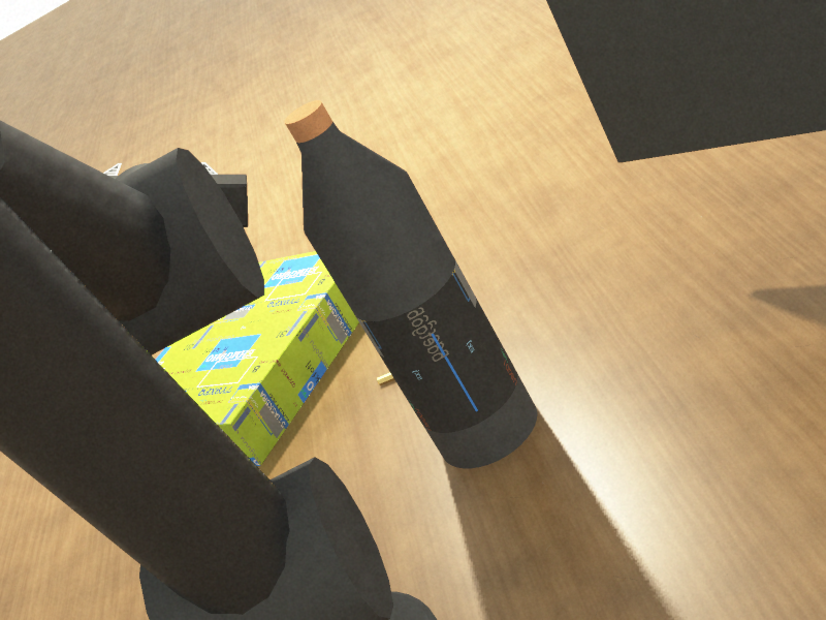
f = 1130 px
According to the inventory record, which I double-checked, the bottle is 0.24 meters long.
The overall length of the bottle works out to 0.24 meters.
